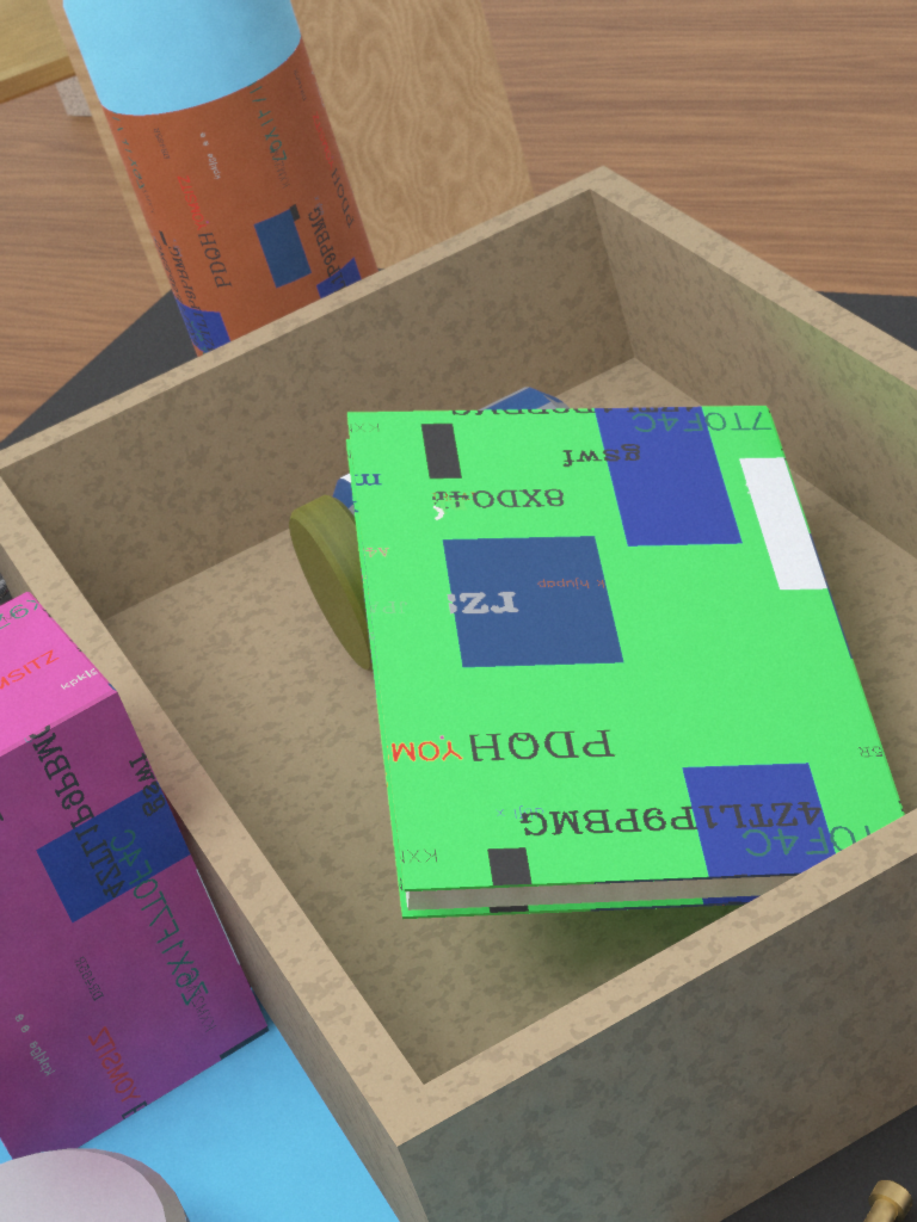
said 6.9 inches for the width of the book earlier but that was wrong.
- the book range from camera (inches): 26.1
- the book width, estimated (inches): 5.3
